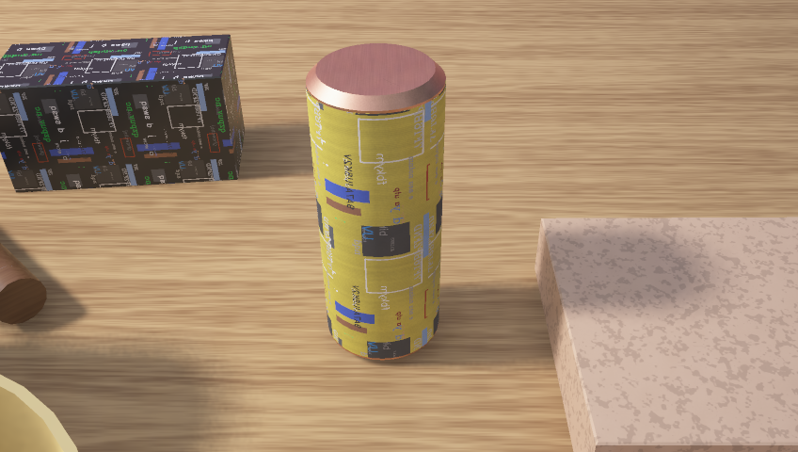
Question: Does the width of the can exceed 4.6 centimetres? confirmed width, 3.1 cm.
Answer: no

